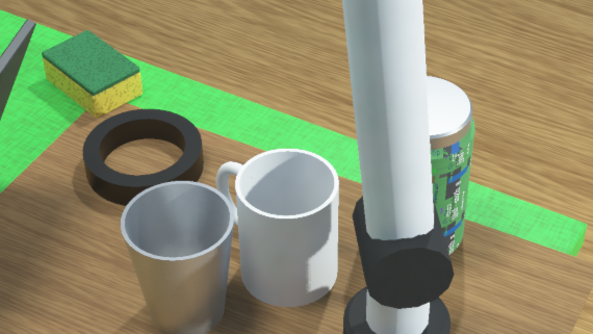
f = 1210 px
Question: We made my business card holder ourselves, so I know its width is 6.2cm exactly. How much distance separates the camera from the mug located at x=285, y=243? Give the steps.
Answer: Physical size ≈ 7.9 cm
Edge pixels: (239, 240), (338, 214)
Apparent size = √((338 − 239)² + (240 − 214)²) = 102 px
Depth = focal length × physical size ÷ apparent size = 1210 × 7.9 ÷ 102 = 93.7 cm
